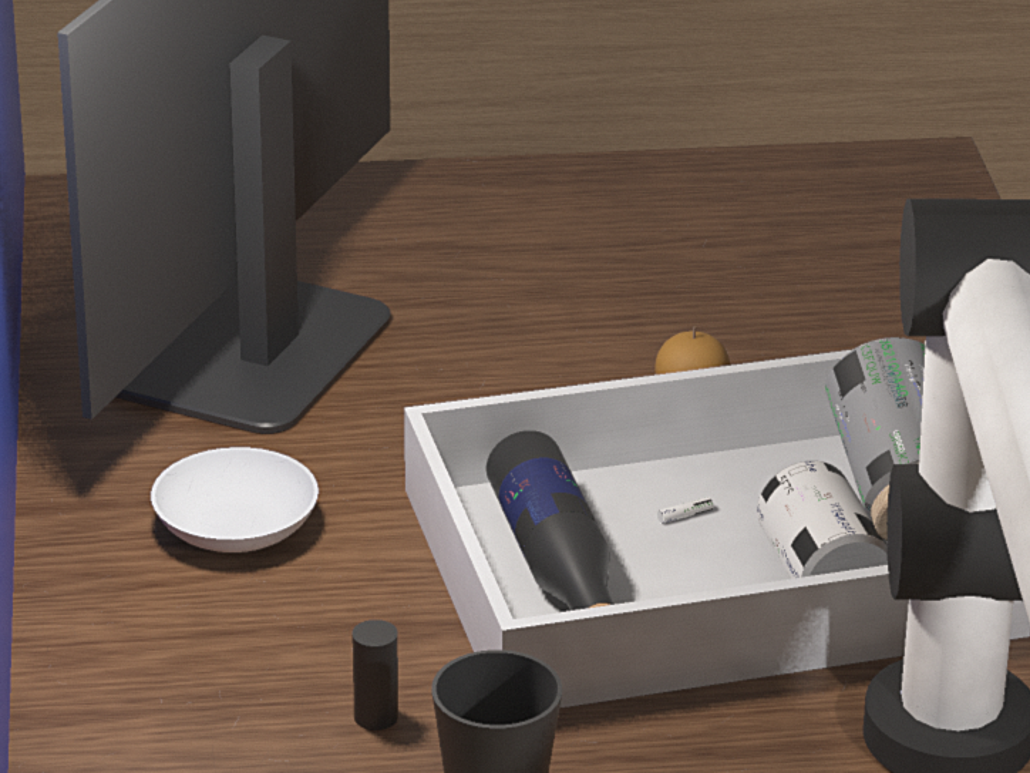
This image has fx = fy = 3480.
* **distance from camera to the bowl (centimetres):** 268
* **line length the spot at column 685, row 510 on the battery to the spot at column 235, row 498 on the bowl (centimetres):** 35
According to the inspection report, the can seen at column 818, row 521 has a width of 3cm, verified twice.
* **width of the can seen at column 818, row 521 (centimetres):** 3
